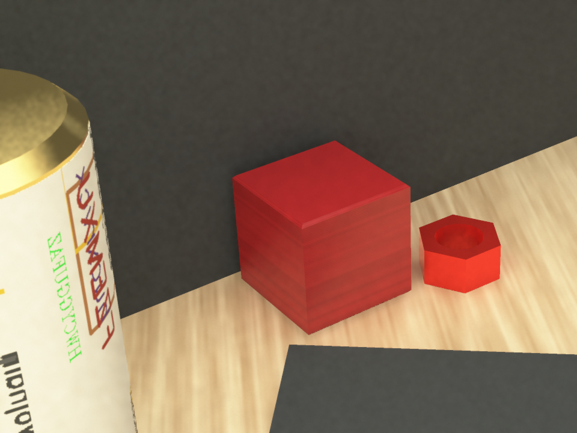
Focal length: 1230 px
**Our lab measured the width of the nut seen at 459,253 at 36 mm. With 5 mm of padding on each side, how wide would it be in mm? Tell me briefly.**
That comes to 46 mm.

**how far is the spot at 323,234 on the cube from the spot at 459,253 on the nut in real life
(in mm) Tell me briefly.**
I get 71 mm.

